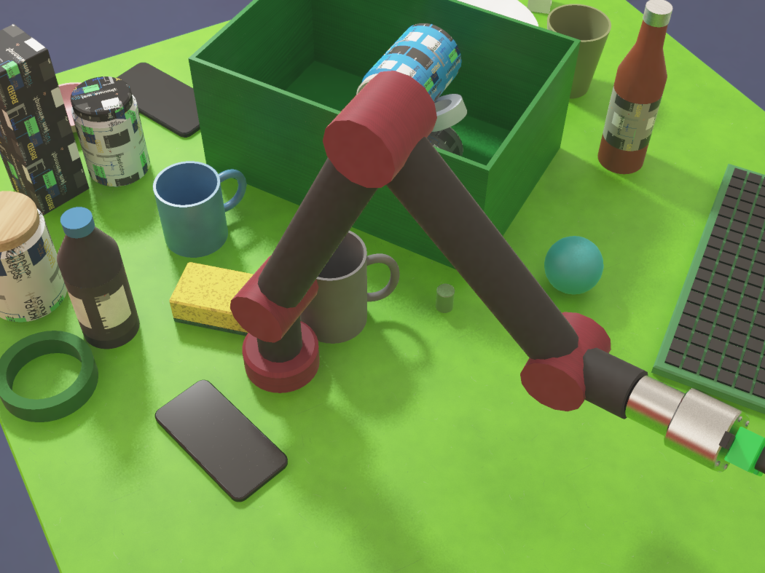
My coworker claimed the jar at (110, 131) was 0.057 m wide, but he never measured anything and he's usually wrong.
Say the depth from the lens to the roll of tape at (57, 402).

1.01 m

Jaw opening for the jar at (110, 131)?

0.075 m

